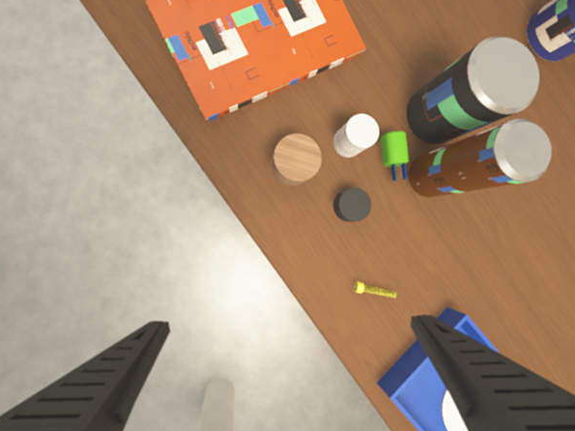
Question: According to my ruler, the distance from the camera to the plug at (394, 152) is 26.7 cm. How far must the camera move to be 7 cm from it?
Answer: 19.7 cm

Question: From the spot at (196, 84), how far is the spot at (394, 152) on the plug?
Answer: 18.1 cm

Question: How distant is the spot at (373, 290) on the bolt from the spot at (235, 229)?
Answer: 52.3 cm

